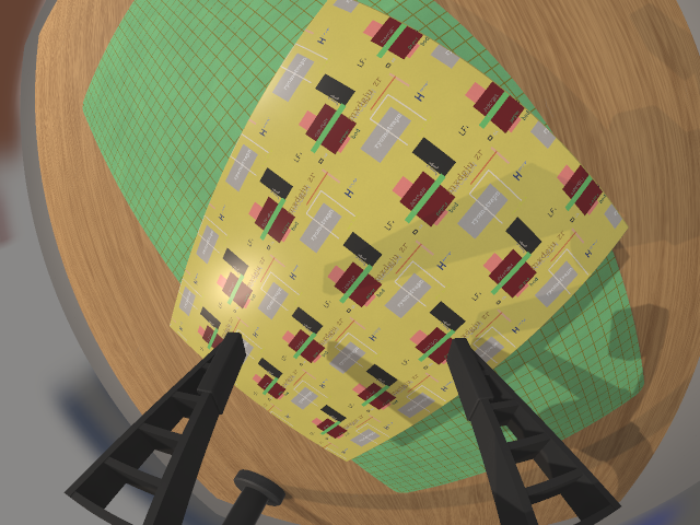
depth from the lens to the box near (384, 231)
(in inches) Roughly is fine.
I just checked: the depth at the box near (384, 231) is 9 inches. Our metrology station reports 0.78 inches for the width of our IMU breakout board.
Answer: 9 inches.
